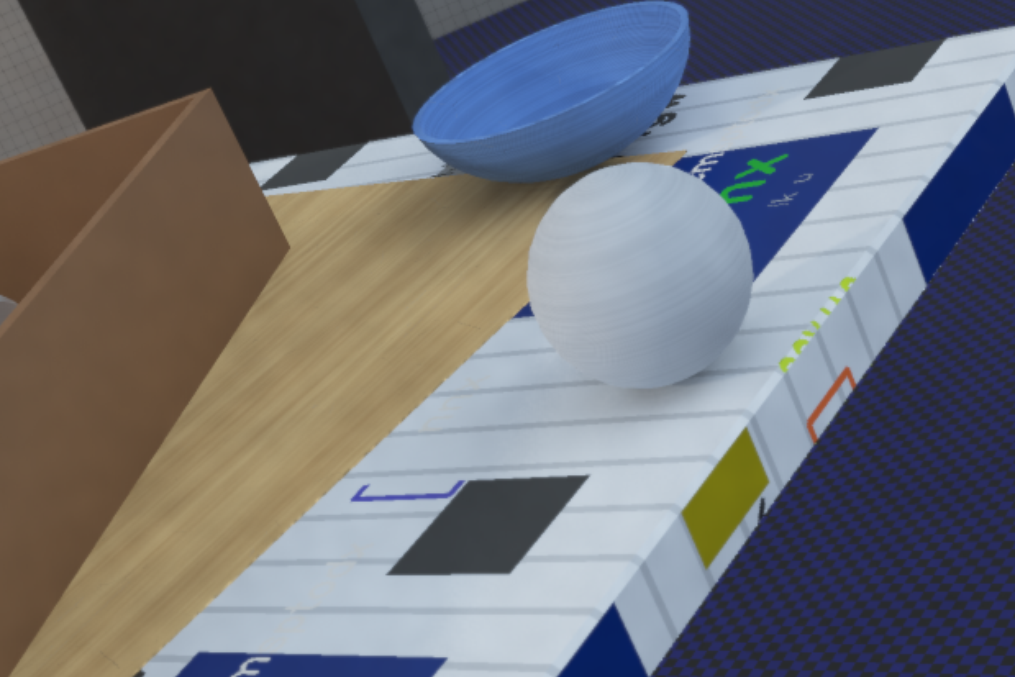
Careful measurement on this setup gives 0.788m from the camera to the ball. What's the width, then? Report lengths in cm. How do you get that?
Distance from the camera = 78.8 cm, as given
Opposite edges: (528, 275), (751, 275)
Apparent size = 751 - 528 = 223 px
Focal length ≈ 2170 px
Real size = distance from the camera · apparent size / focal length = 78.8 · 223 / 2170 = 8.1 cm
